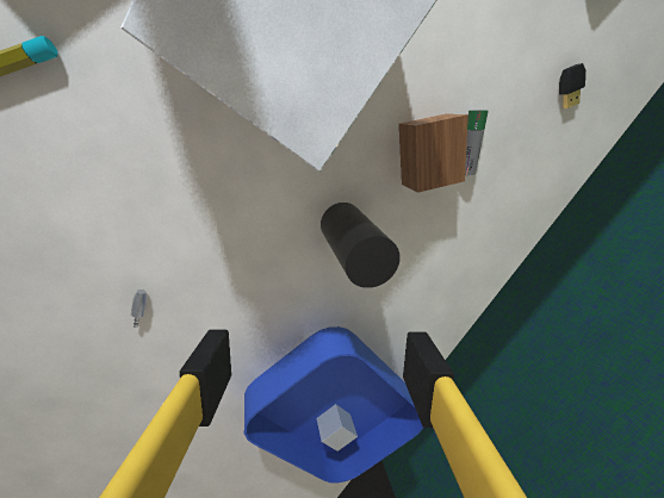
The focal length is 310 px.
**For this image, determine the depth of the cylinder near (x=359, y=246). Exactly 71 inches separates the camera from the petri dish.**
7.7 inches

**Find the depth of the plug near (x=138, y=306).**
9.8 inches

